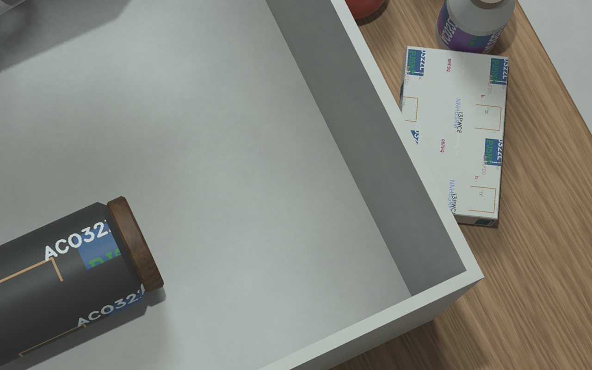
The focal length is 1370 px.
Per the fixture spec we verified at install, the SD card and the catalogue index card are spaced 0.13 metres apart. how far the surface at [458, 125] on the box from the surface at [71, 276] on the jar Around 0.323 metres, point to point.
